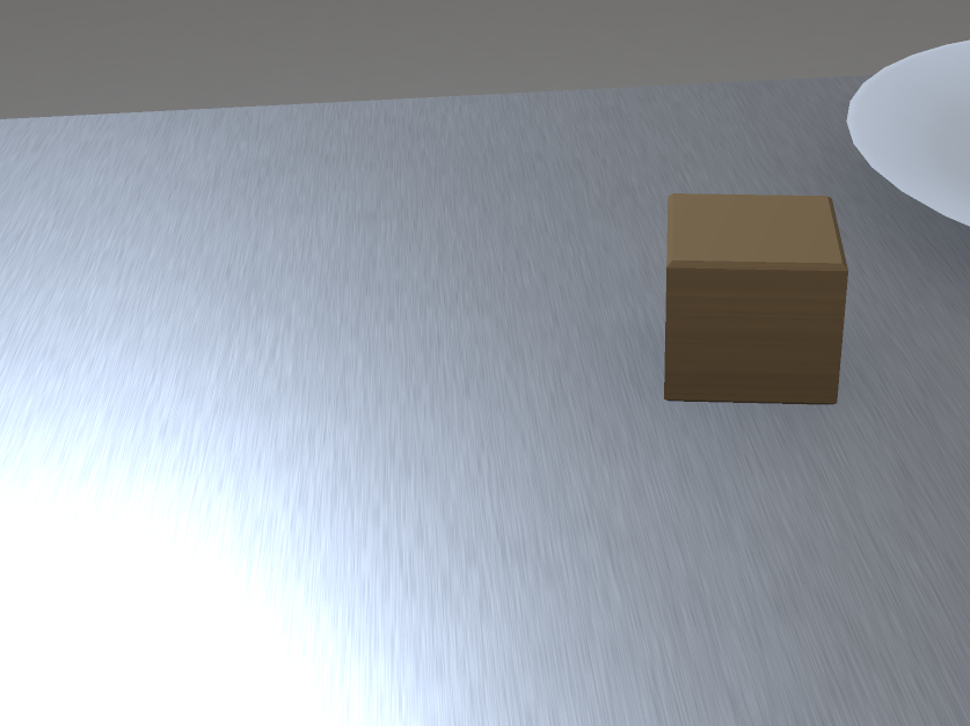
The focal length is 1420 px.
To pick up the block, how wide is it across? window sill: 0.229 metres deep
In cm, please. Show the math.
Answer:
Depth ≈ 30.7 cm
Opposite edges: (667, 297), (845, 300)
Size in pixels = sqrt((845 - 667)^2 + (300 - 297)^2) = 178 px
True size = depth * size in pixels / focal length = 30.7 * 178 / 1420 = 3.8 cm
